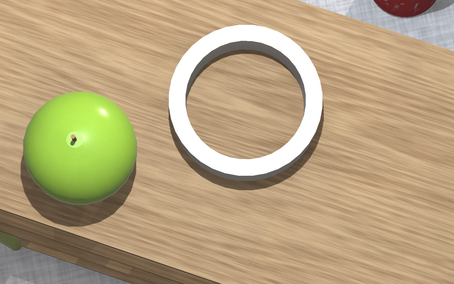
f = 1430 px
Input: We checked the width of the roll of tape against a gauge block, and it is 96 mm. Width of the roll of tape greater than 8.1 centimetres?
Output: Yes
